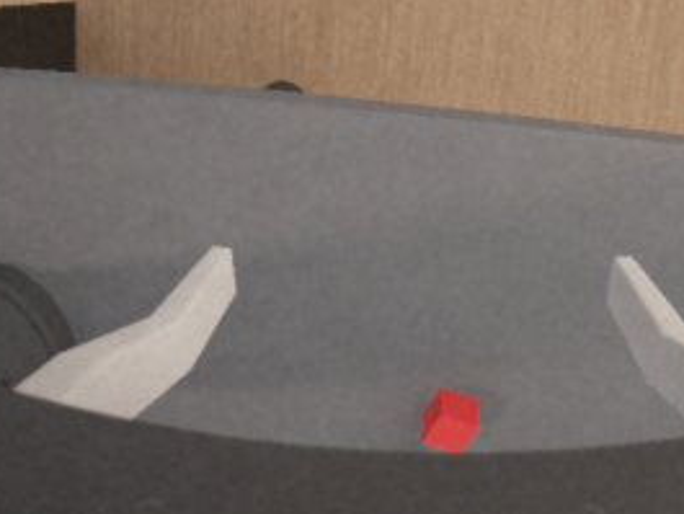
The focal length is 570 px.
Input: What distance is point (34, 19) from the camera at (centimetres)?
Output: about 83.1 centimeters
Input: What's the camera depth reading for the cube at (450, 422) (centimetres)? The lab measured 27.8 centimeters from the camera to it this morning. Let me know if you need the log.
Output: 27.8 centimeters
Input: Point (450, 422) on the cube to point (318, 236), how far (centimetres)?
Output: about 11.3 centimeters
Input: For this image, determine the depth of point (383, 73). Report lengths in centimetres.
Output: about 91.8 centimeters
